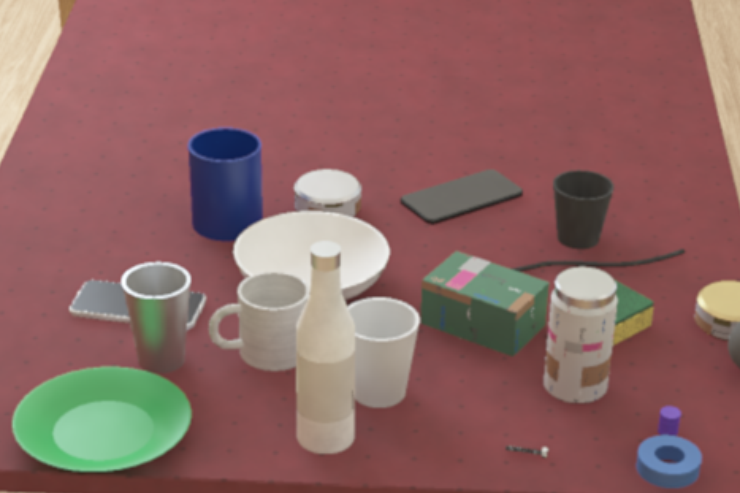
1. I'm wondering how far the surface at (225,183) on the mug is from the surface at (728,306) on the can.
2 ft
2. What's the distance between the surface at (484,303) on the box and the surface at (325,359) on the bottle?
0.9 ft
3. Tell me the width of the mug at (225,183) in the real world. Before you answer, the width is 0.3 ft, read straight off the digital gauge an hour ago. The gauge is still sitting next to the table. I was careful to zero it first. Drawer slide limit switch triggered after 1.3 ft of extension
0.3 ft
